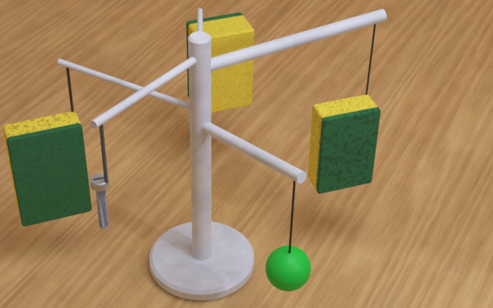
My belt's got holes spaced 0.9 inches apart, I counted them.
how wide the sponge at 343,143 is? roughly 2.5 inches
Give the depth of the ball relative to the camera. roughly 30.8 inches
